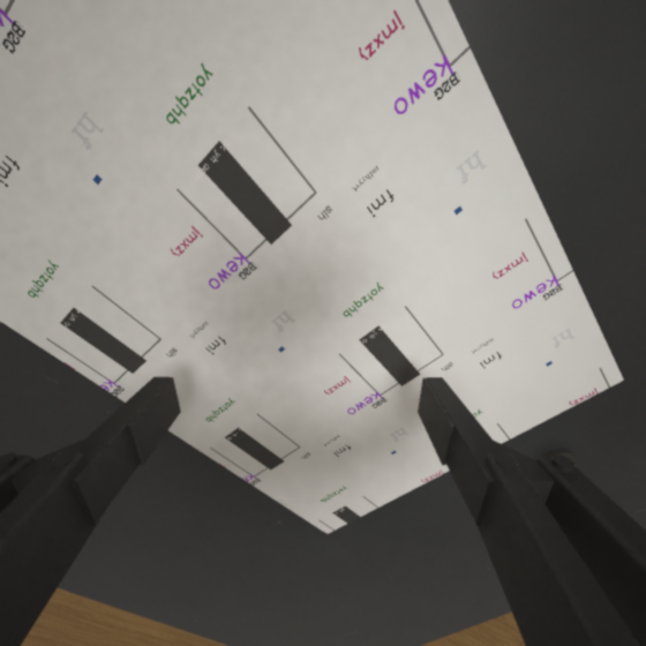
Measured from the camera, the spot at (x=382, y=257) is 4.8 in away.
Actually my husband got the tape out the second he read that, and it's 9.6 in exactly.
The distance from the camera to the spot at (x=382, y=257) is 9.6 in.
